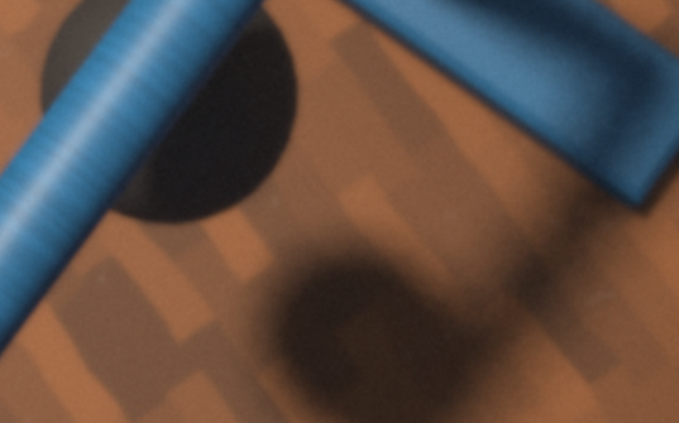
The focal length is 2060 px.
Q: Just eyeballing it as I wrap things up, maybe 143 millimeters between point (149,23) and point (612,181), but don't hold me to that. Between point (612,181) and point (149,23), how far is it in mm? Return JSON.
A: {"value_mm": 183}
